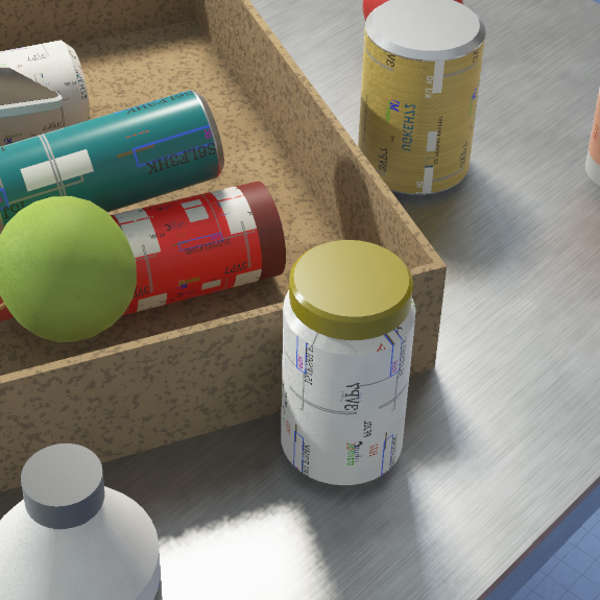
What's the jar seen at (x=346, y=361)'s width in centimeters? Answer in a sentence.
It measures about 6.1 centimeters.
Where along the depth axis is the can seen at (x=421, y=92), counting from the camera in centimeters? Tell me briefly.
83.2 centimeters, roughly.
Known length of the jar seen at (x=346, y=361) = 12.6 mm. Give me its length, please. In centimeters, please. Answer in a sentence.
That 12.6 mm doesn't fit this picture. I'd estimate 12.6 centimeters.
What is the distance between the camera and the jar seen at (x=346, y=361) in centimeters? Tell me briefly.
63.7 centimeters or so.
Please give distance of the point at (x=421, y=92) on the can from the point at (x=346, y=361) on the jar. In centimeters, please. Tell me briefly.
~24.6 centimeters
